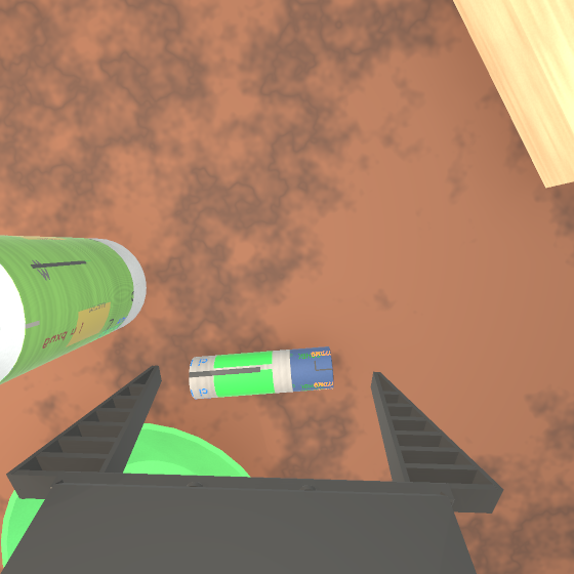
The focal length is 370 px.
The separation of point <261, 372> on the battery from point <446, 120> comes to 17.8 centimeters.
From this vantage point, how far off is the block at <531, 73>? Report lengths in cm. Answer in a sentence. Along the camera's viewing axis, the block at <531, 73> is 18.1 cm out.
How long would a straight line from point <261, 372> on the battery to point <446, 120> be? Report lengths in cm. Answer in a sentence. Between point <261, 372> on the battery and point <446, 120>, the distance is 17.8 cm.
